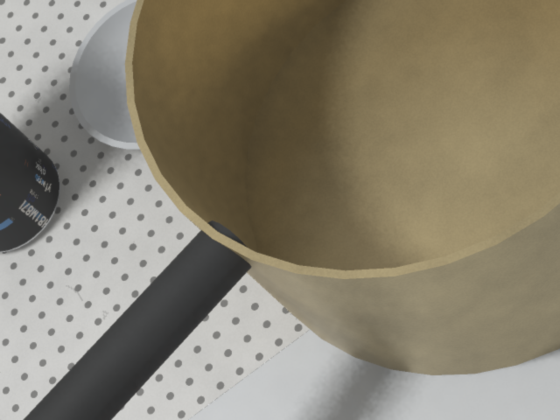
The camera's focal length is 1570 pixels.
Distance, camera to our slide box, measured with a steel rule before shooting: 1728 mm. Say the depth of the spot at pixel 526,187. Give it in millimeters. 633
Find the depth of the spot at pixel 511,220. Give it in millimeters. 629
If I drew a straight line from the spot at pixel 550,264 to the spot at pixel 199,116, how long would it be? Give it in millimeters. 171
